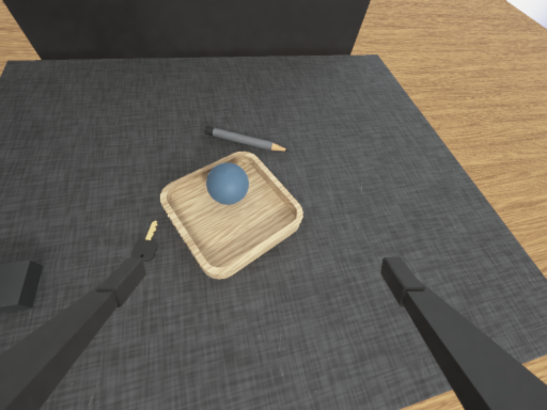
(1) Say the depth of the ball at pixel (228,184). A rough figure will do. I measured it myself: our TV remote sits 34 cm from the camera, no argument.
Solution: The depth is 32 cm.
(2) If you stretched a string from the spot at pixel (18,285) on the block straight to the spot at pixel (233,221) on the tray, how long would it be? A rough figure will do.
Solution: Straight line: 23 cm.
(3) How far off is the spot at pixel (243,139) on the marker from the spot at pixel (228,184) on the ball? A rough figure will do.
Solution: Estimated: 13 cm.
